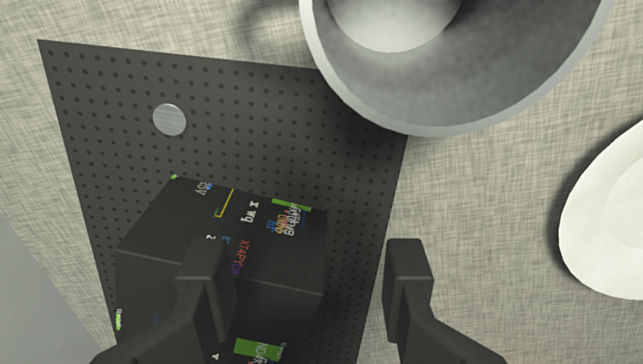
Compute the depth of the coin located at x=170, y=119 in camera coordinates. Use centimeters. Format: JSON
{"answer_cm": 21.3}
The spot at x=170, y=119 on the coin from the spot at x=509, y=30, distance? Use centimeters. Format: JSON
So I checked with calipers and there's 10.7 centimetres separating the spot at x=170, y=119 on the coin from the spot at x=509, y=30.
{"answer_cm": 10.7}
